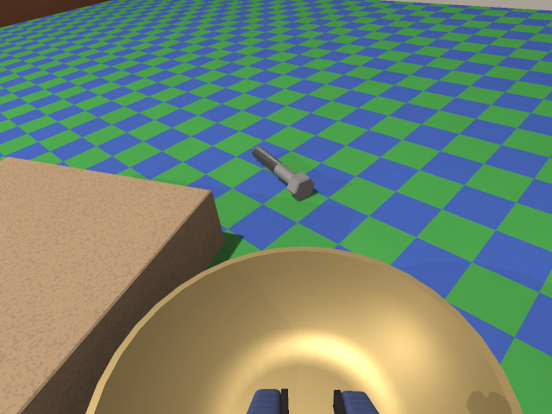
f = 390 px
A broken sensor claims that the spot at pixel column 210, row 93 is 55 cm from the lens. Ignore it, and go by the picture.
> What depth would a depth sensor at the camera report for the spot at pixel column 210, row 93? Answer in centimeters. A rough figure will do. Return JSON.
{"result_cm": 45}
